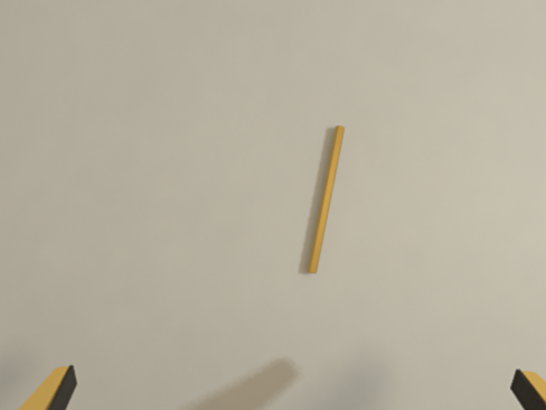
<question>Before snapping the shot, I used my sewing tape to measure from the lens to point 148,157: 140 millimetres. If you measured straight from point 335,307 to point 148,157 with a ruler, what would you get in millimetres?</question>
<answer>74</answer>
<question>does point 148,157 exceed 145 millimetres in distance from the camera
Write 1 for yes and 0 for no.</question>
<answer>0</answer>
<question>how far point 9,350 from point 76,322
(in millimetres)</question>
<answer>21</answer>
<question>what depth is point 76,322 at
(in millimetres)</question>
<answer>134</answer>
